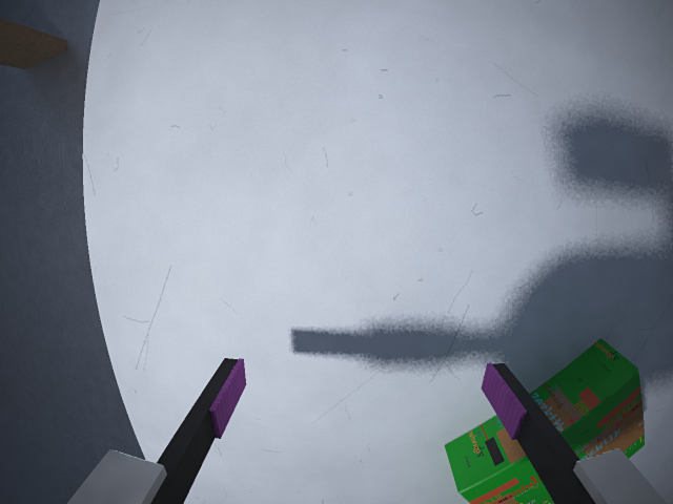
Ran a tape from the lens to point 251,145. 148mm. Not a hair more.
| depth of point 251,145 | 148mm |
